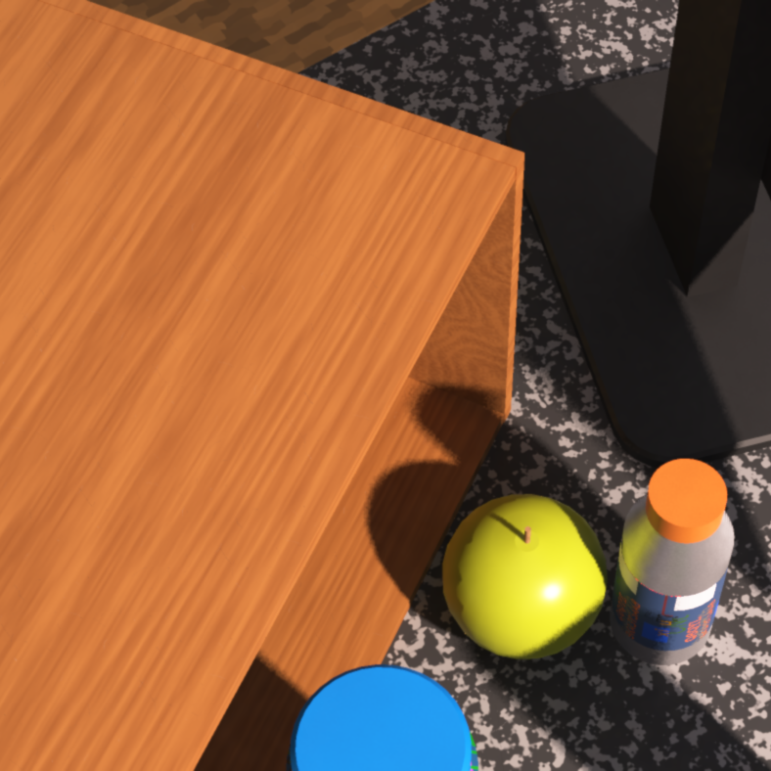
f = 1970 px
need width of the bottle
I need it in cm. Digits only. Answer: 4.2
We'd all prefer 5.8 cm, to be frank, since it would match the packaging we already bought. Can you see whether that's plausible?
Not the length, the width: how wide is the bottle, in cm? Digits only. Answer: 4.2
